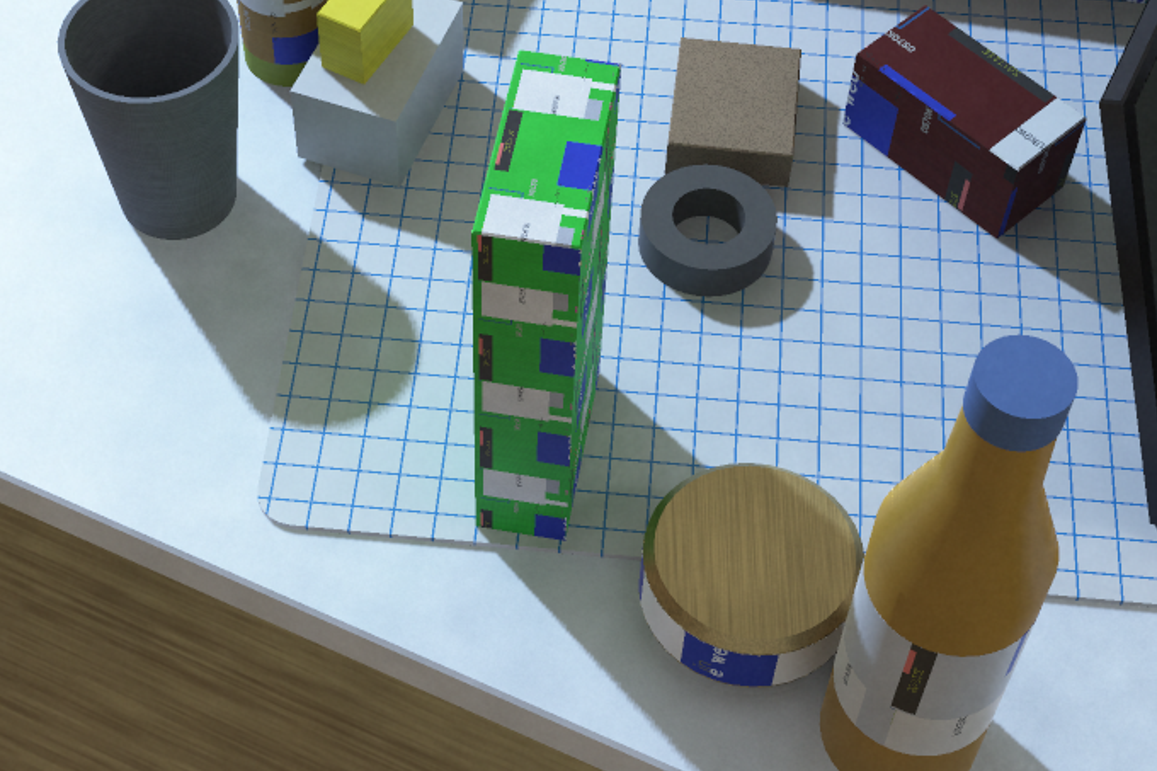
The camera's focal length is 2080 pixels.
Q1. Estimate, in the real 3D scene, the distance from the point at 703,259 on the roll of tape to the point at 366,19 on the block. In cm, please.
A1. Roughly 17.9 centimetres in a straight line.

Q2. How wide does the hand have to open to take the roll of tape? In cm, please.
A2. 5.8 centimetres wide.

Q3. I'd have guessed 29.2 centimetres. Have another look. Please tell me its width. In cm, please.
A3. 5.8 centimetres, roughly.

